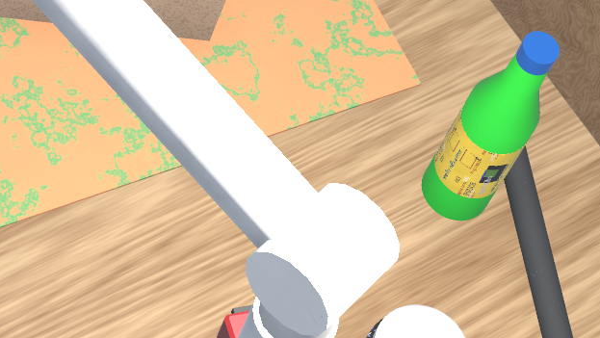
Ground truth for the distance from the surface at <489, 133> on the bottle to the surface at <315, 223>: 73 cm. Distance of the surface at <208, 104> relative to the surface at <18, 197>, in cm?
77 cm
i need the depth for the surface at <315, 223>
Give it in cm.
205 cm
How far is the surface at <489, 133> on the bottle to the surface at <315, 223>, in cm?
73 cm
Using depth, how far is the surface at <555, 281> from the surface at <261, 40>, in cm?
42 cm
